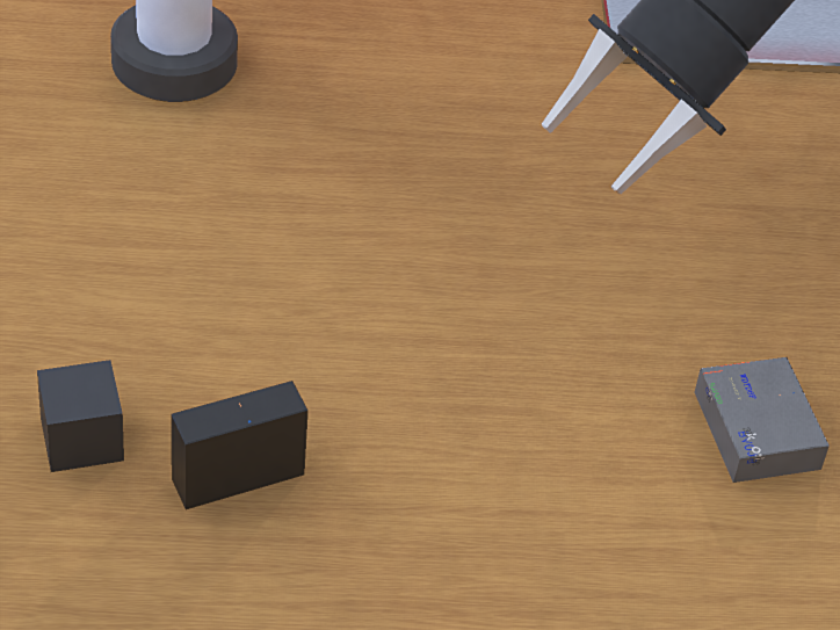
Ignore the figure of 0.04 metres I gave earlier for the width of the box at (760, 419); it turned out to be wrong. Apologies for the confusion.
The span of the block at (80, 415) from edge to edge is 0.05 metres.
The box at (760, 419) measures 0.08 metres across.
